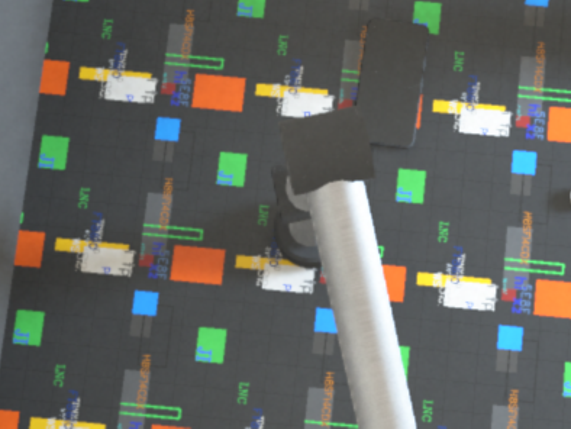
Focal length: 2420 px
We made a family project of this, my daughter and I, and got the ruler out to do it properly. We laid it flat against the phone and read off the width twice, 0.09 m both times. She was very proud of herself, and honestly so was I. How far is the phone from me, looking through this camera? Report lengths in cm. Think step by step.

Real size ~ 9.0 cm (as stated)
Endpoints: (360, 79), (420, 87)
Size in pixels = sqrt((420 - 360)**2 + (87 - 79)**2) = 61 px
Distance from the camera = focal length * real size / size in pixels = 2420 * 9.0 / 61 = 357.0 cm
